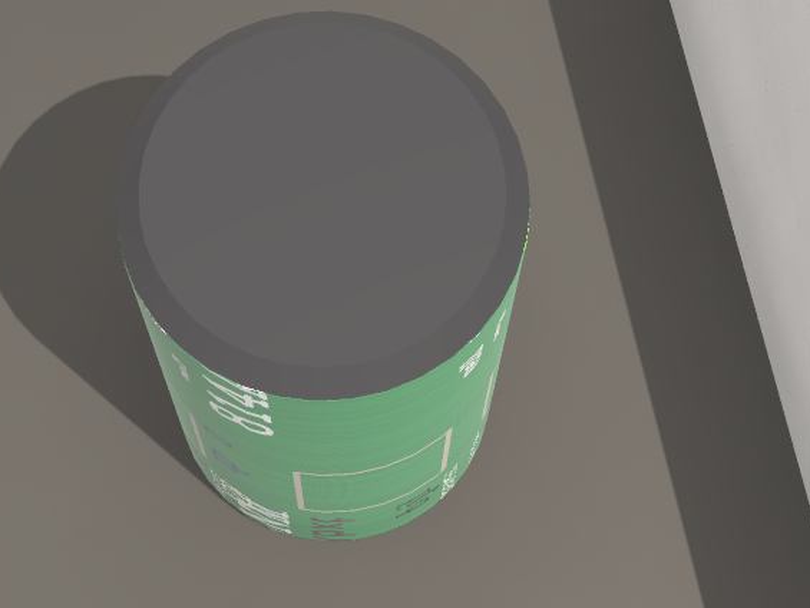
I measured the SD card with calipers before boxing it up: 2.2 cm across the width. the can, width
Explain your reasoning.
Distance from the camera ≈ 32.5 cm
Endpoints: (151, 337), (530, 203)
Apparent span = sqrt((530 - 151)^2 + (337 - 203)^2) = 402 px
Focal length ≈ 2030 px
True span = distance from the camera * apparent span / focal length = 32.5 * 402 / 2030 = 6.4 cm
